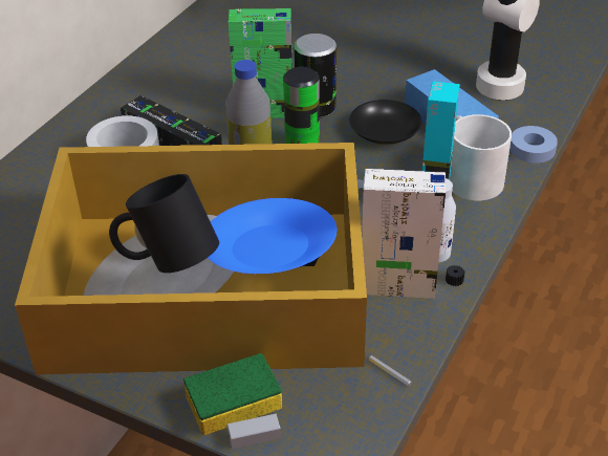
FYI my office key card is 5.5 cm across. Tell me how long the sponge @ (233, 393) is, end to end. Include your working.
Distance from the camera ~ 115.0 cm
Edges: (190, 407), (275, 379)
Apparent span = sqrt((275 - 190)**2 + (407 - 379)**2) = 89 px
Focal length ~ 1000 px
Actual span = distance from the camera * apparent span / focal length = 115.0 * 89 / 1000 = 10.2 cm
